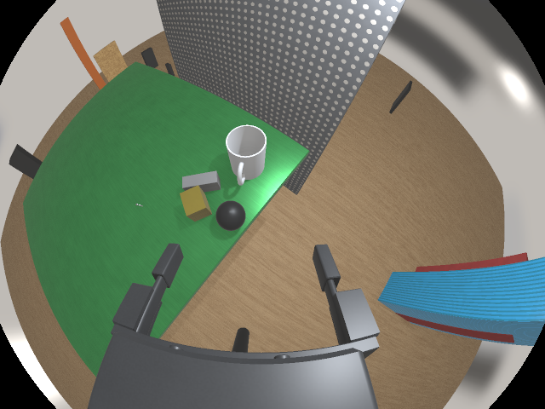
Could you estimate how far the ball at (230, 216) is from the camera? That's 36.7cm.
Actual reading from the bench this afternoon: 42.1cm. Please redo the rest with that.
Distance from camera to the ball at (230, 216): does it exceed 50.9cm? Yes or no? no
